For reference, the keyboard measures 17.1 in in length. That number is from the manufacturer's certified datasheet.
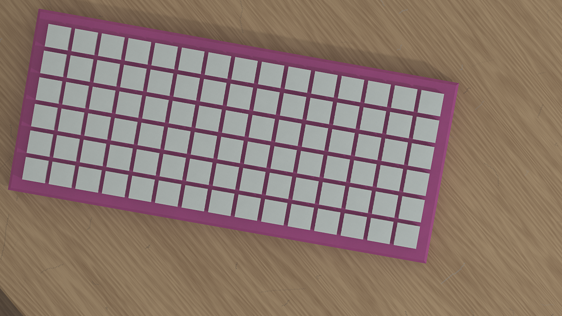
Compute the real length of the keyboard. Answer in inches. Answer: It's 17.1 in long.
